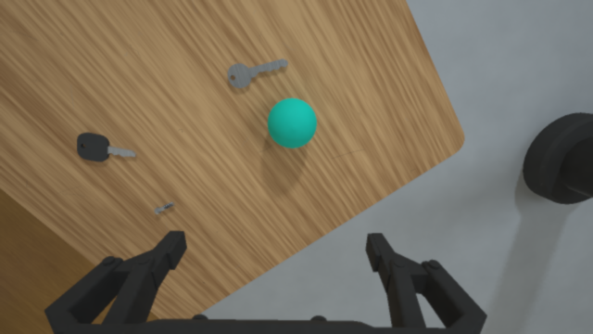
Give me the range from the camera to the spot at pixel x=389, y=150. Roughly 25.3 cm.
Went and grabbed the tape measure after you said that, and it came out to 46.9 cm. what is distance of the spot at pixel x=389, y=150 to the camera The camera is 46.9 cm from the spot at pixel x=389, y=150.
